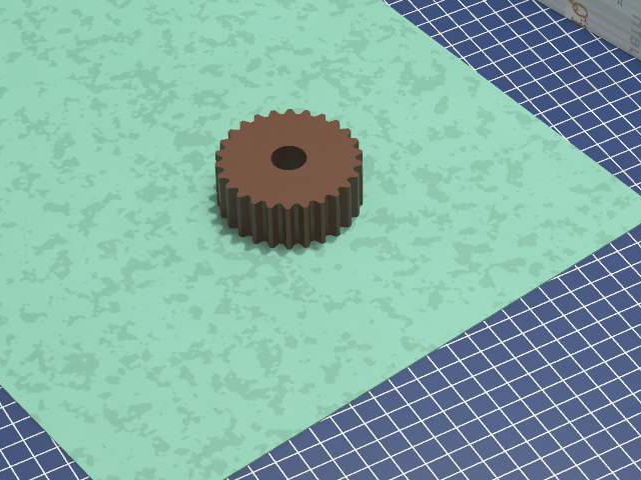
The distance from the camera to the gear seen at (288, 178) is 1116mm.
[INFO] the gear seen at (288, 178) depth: 1116mm
